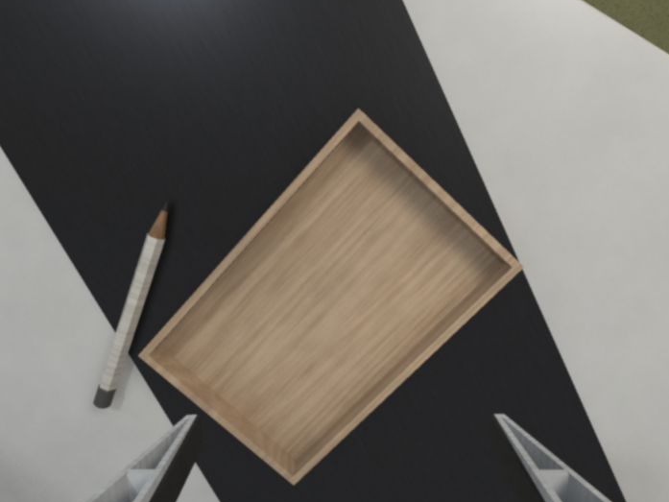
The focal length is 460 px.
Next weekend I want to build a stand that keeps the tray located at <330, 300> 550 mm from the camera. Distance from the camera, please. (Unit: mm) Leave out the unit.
258
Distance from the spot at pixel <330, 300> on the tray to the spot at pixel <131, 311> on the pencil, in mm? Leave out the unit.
111
